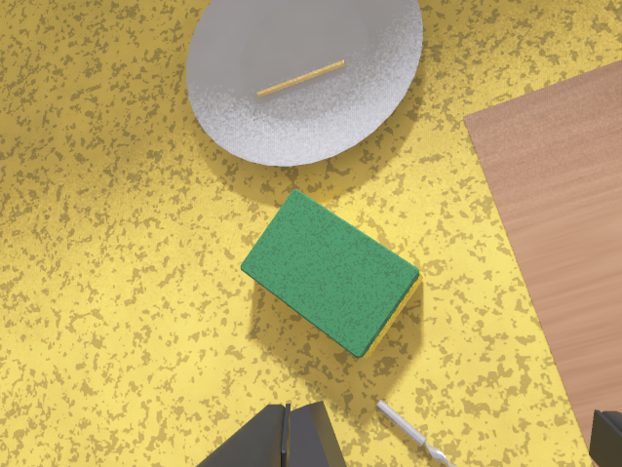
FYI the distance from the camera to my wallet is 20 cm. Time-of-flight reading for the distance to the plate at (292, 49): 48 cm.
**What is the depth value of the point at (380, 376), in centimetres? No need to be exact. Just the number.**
40

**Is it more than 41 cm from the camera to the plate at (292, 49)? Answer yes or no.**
yes

